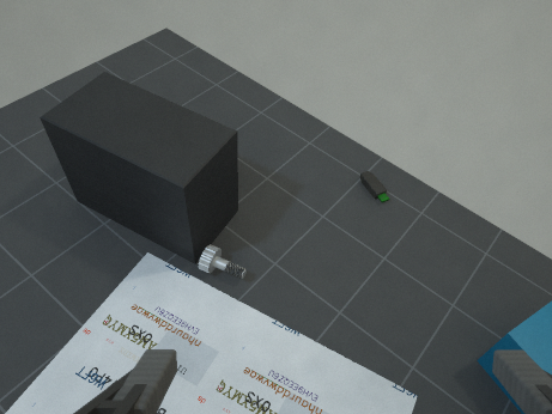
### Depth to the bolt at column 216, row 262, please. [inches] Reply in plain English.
Somewhere near 12.9 inches.

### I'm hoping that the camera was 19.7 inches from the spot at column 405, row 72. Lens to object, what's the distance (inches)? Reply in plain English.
70.6 inches, roughly.

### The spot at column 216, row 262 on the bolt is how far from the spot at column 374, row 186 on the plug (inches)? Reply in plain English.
roughly 5.9 inches

